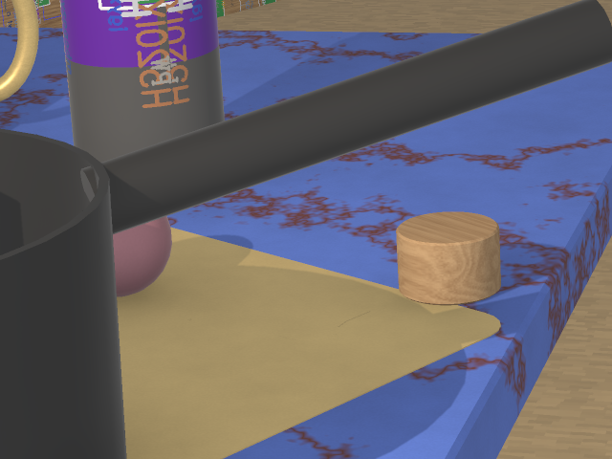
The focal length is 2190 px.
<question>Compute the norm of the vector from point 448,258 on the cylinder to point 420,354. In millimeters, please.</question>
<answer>Around 51 millimeters.</answer>
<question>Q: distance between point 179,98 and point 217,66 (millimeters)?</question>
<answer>Approximately 28 millimeters.</answer>
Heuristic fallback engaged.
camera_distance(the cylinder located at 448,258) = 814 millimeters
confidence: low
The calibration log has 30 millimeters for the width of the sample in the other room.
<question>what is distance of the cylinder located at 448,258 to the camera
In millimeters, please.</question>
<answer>790 millimeters or so.</answer>
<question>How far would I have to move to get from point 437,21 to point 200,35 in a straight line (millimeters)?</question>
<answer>Looks like 4030 millimeters.</answer>
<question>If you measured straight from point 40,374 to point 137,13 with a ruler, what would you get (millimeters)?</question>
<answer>Somewhere around 326 millimeters.</answer>
